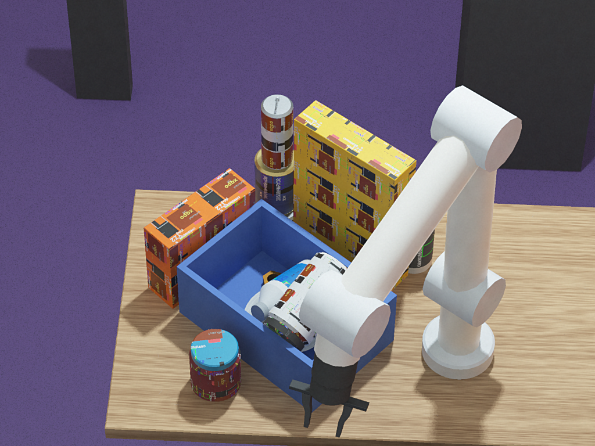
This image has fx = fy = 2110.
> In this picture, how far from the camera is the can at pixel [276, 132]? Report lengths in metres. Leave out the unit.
3.46
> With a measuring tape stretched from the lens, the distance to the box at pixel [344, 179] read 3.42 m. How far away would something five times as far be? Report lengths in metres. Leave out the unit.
17.1
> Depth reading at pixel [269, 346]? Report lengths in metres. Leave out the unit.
3.36
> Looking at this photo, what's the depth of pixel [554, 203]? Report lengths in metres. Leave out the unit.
4.81
